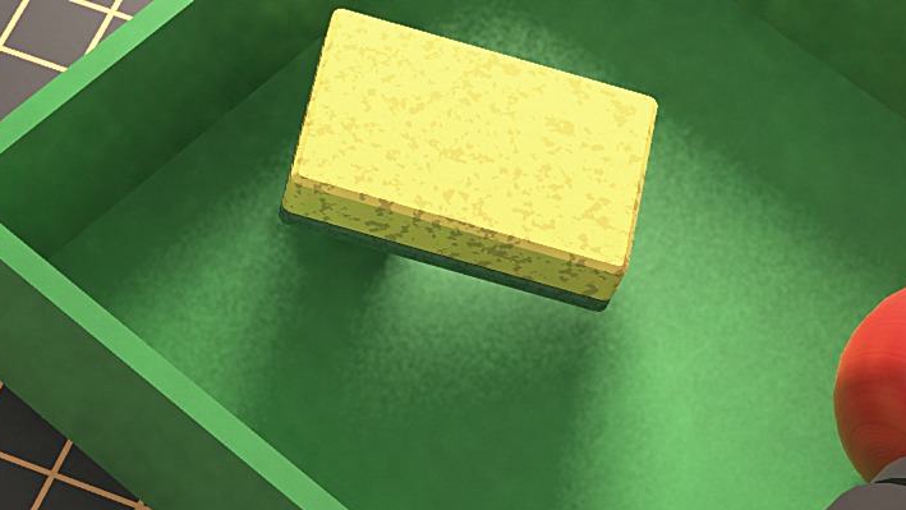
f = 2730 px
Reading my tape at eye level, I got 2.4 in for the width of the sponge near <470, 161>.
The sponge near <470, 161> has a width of 2.4 in.
